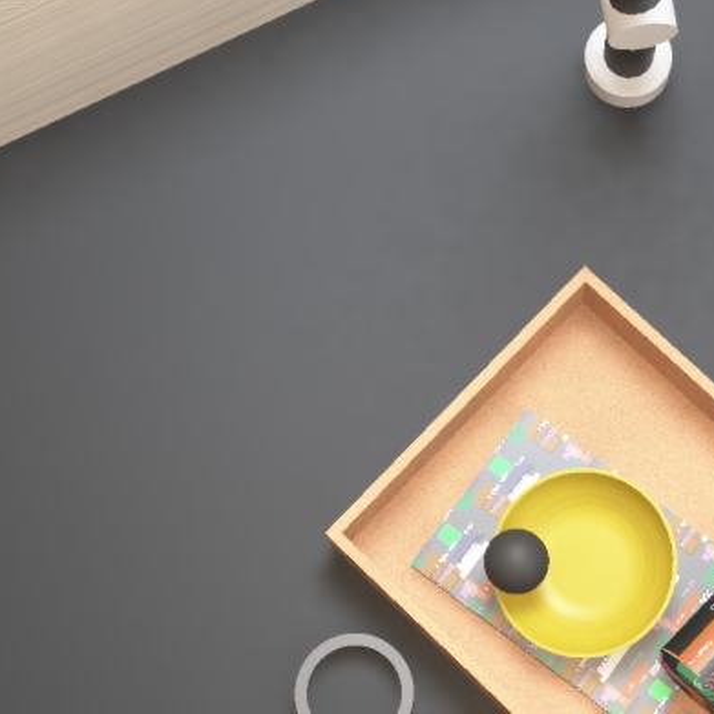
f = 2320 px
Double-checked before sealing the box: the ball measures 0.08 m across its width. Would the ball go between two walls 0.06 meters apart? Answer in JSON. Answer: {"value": false}
